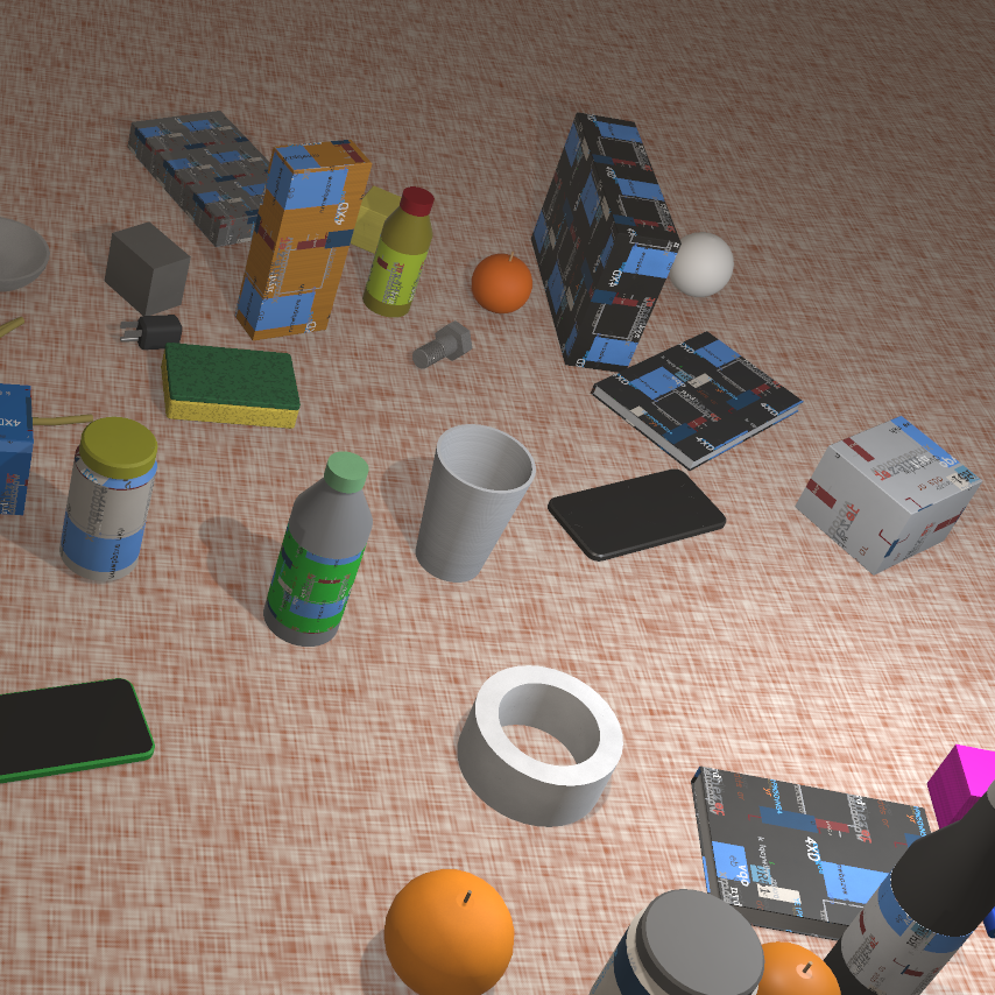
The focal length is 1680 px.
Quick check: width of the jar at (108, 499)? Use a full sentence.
Measured across, the jar at (108, 499) comes to 5.9 centimetres.
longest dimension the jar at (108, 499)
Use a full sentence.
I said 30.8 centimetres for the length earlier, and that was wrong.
The span of the jar at (108, 499) along its longest direction is 12.8 centimetres.
